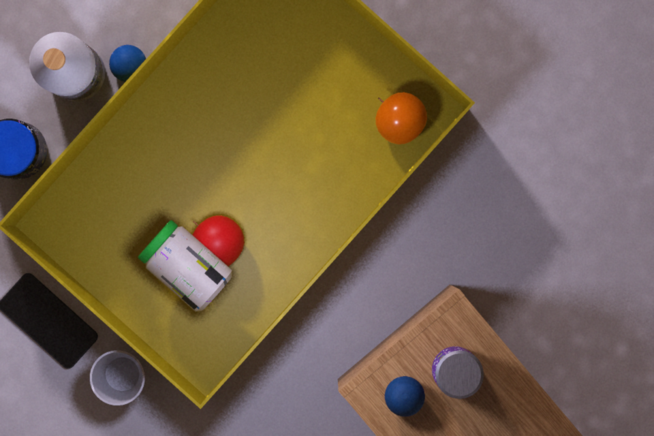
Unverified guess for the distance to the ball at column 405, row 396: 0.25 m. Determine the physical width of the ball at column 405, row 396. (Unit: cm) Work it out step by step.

Distance: about 341.5 cm
Endpoints: (385, 396), (424, 396)
Apparent span = 424 - 385 = 39 px
Focal length: about 2450 px
True span = distance * apparent span / focal length = 341.5 * 39 / 2450 = 5.4 cm
